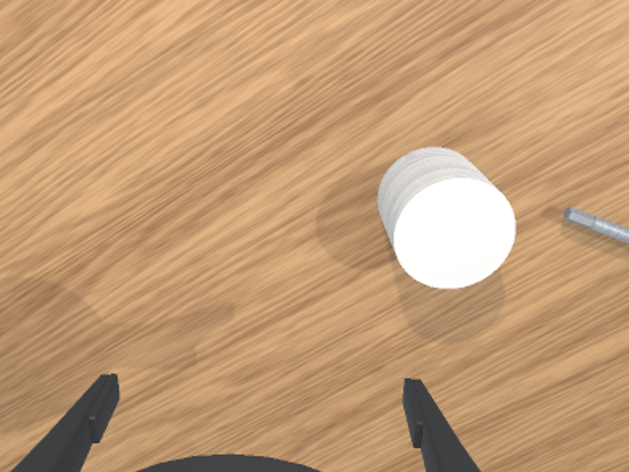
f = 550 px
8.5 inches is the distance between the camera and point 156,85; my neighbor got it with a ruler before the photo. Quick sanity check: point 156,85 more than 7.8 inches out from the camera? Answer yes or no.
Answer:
Yes.
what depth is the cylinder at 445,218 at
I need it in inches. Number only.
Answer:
8
